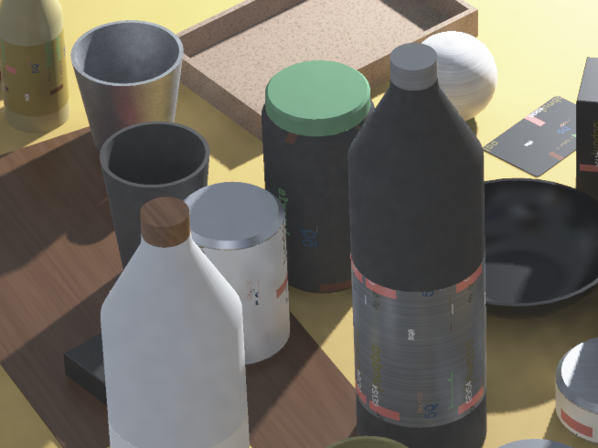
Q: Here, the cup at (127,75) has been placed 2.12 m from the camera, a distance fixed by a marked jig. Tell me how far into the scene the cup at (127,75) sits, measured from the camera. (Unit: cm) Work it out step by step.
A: Distance ≈ 212.0 cm (your figure)
Answer: 212.0 cm
